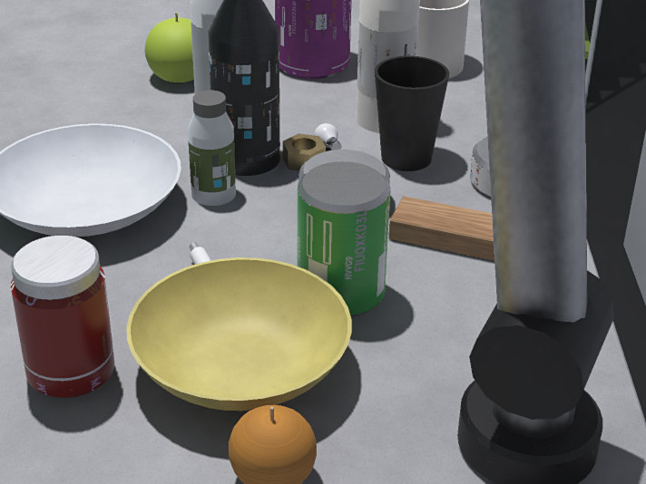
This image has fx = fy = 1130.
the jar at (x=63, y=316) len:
12 centimetres.
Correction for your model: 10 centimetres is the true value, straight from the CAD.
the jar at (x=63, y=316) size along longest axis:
10 centimetres.
